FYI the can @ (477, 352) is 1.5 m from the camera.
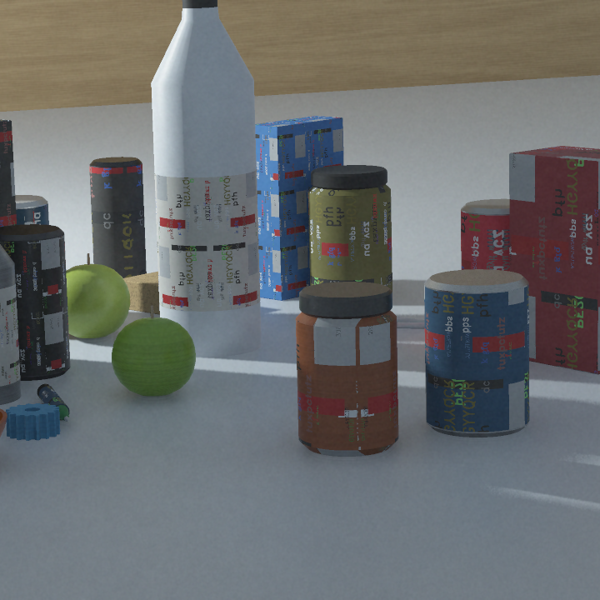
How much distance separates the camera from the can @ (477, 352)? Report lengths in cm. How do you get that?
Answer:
Distance from the camera: about 150.0 cm (your figure)
No estimate is needed, so the answer is 150.0 cm.
